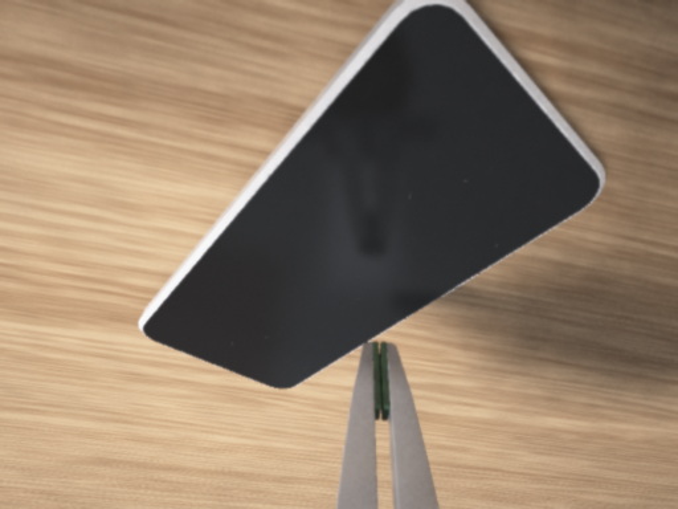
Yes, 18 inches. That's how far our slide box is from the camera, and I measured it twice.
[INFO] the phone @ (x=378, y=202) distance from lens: 4.4 inches
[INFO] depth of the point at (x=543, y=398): 8.2 inches
